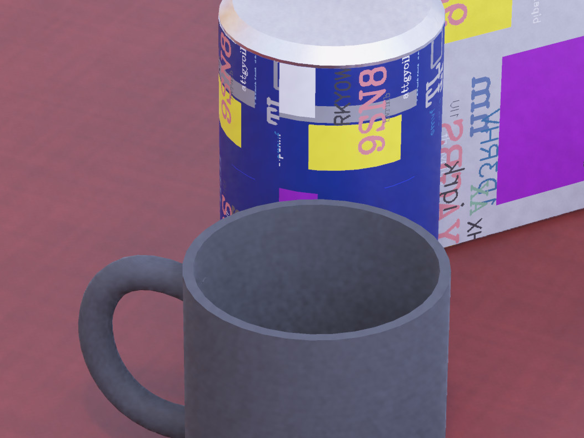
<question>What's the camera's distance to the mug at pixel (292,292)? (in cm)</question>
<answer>Roughly 94 centimeters.</answer>
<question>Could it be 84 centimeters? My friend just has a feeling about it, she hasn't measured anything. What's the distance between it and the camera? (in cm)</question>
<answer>Roughly 94 centimeters.</answer>
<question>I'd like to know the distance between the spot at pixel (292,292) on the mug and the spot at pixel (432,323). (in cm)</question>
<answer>Roughly 7 centimeters.</answer>
